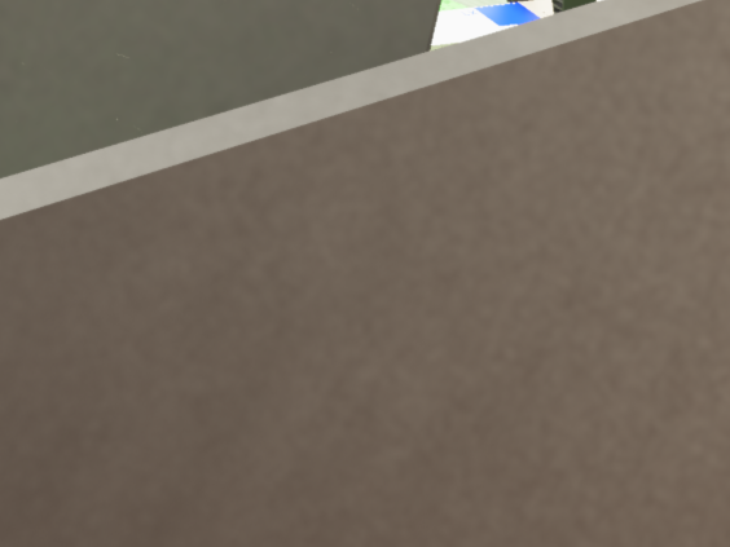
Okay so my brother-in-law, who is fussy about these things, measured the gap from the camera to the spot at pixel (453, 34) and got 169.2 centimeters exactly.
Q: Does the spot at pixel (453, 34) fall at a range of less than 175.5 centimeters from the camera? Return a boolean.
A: true
